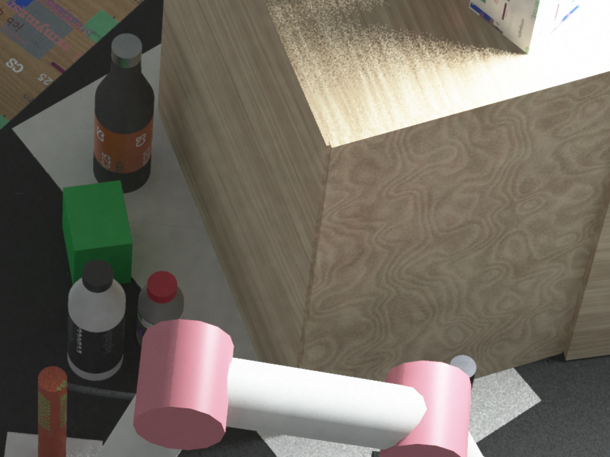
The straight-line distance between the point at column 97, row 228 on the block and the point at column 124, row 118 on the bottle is 0.11 m.
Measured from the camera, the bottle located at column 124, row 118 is 3.42 m away.
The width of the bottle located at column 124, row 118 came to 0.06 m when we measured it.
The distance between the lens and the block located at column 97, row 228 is 3.48 m.
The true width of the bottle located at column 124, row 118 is 0.06 m.
